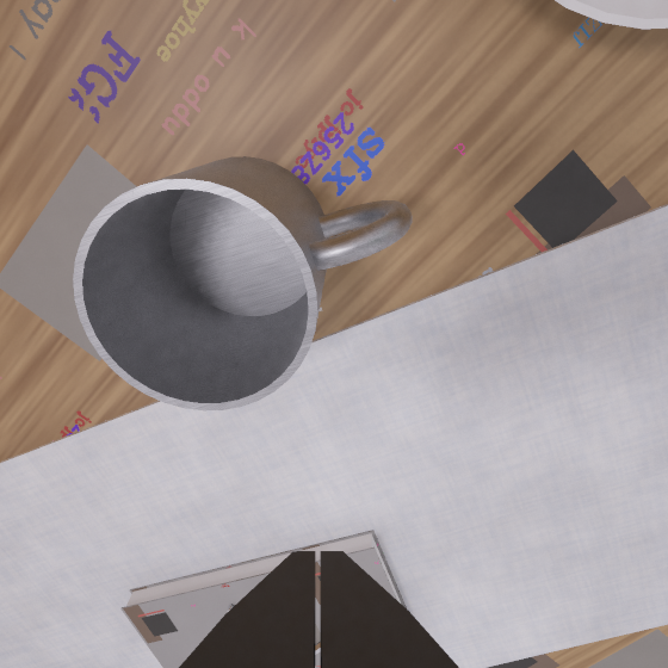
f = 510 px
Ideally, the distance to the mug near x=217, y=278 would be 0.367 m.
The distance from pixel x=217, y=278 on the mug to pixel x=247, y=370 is 0.07 m.
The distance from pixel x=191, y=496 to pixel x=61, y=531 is 0.092 m.
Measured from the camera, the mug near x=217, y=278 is 0.253 m away.
